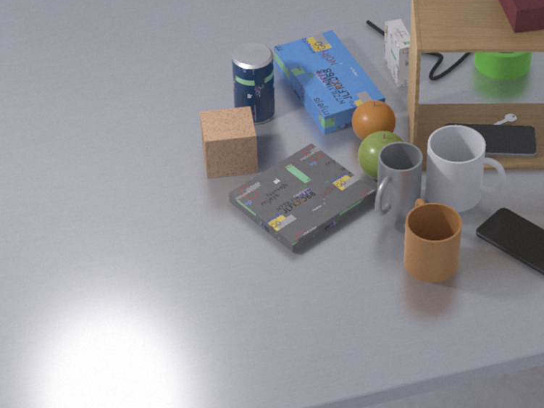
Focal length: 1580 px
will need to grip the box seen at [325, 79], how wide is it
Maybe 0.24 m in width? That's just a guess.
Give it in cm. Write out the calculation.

Depth ≈ 261.0 cm
Endpoints: (297, 97), (353, 57)
Size in pixels = √((353 - 297)² + (97 - 57)²) = 69 px
Real size = depth · size in pixels / focal length = 261.0 · 69 / 1580 = 11.4 cm
